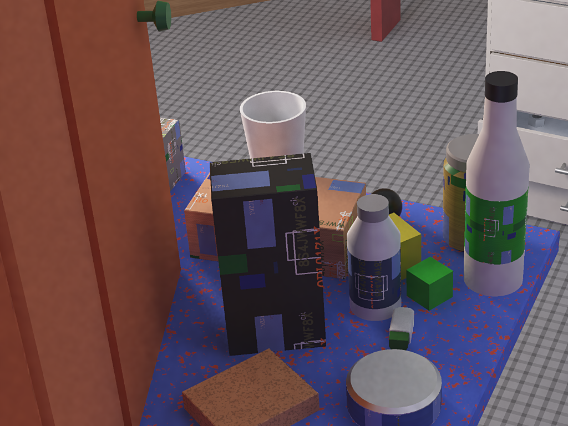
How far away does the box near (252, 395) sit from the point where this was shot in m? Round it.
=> 1.08
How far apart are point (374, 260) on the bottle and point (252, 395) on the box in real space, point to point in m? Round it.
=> 0.18
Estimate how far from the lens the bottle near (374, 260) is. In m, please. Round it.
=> 1.15
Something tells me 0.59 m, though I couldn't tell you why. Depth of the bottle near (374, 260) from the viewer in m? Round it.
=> 1.15
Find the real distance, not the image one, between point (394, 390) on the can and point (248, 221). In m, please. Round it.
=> 0.2
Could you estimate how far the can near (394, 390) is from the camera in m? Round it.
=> 1.06
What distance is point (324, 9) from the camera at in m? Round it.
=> 3.94
